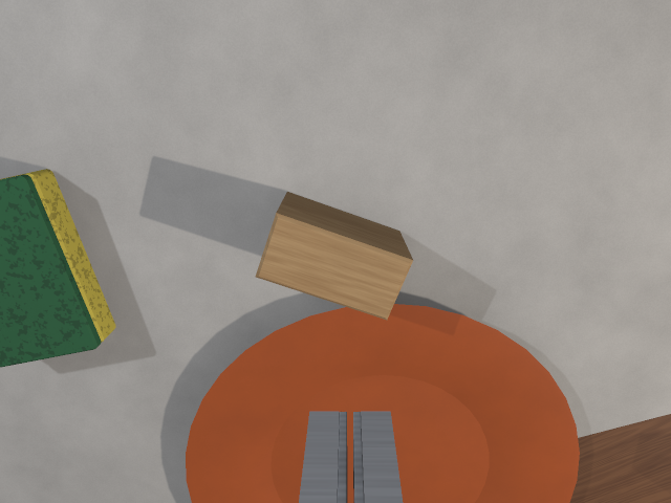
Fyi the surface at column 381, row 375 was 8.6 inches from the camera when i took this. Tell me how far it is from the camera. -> 8.6 inches
